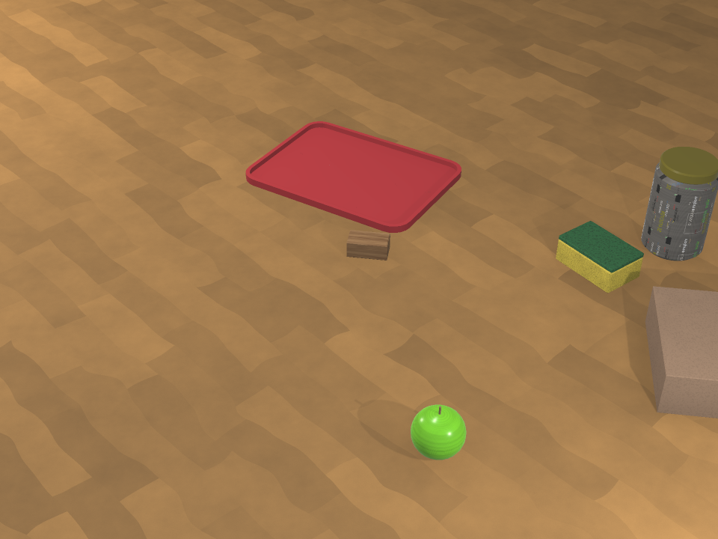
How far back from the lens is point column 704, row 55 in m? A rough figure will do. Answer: roughly 2m
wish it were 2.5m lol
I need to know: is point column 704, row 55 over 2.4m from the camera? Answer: no
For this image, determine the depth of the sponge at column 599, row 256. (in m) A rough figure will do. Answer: roughly 1.4m
